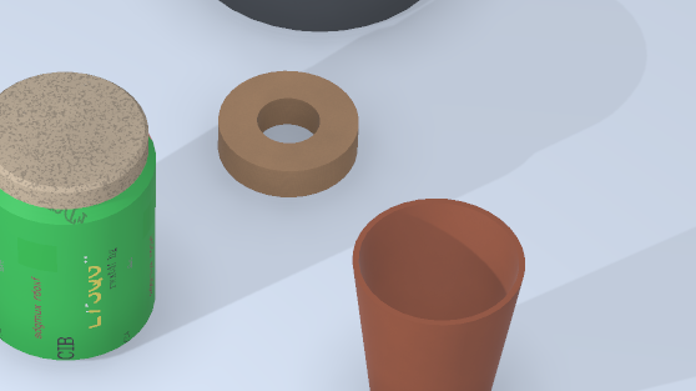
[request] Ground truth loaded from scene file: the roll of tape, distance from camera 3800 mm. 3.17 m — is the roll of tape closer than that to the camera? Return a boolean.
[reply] false
